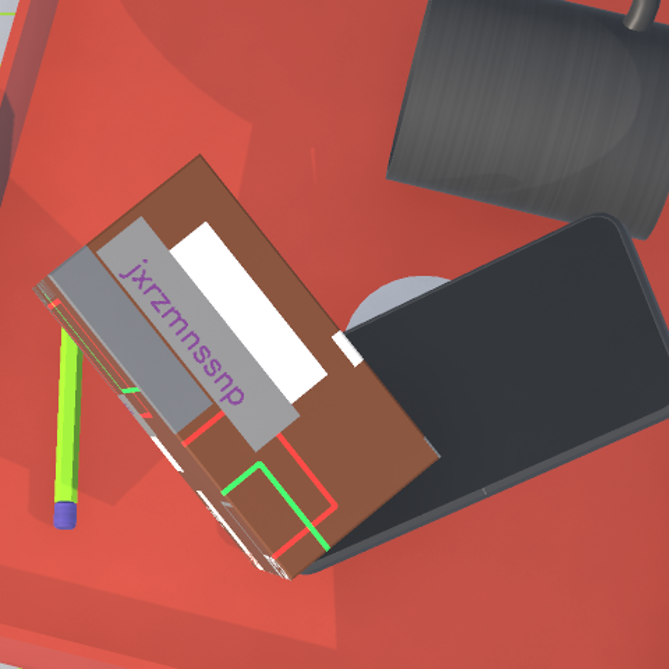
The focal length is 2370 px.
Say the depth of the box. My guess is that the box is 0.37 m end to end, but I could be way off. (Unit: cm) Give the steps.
True span ≈ 12.5 cm
Opposite edges: (116, 221), (359, 525)
Apparent span = √((359 − 116)² + (525 − 221)²) = 389 px
Distance = focal length × true span ÷ apparent span = 2370 × 12.5 ÷ 389 = 76.2 cm
